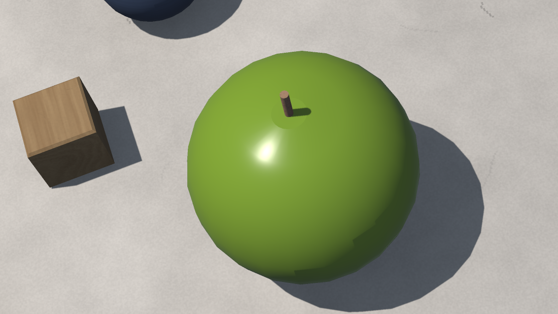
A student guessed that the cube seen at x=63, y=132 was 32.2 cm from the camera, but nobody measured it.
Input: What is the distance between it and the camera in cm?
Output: 35.6
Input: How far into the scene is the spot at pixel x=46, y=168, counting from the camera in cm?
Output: 36.3
